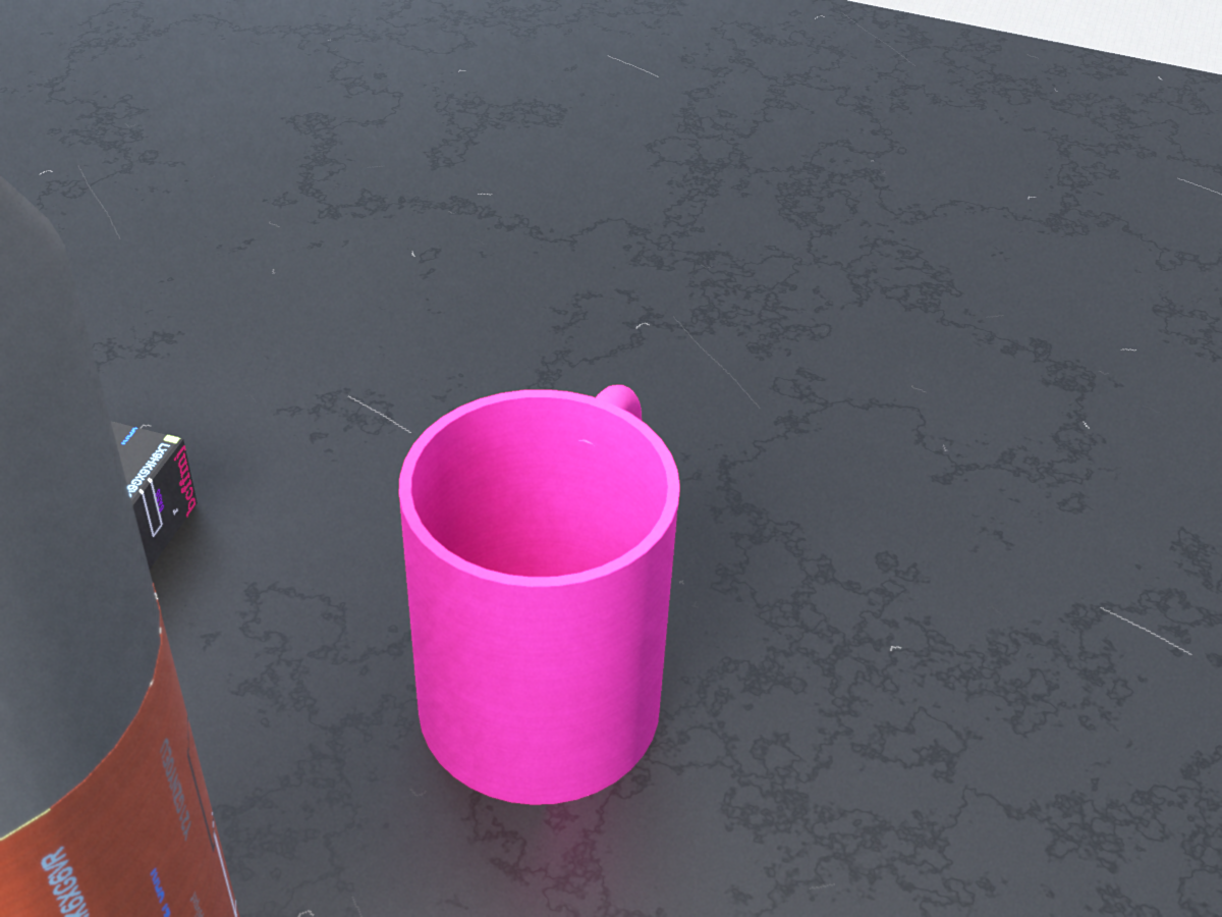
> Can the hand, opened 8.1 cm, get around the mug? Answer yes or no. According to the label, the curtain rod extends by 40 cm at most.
yes
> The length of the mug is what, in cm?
It measures roughly 11.7 cm.
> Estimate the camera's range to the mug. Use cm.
The mug sits about 38.7 cm away.
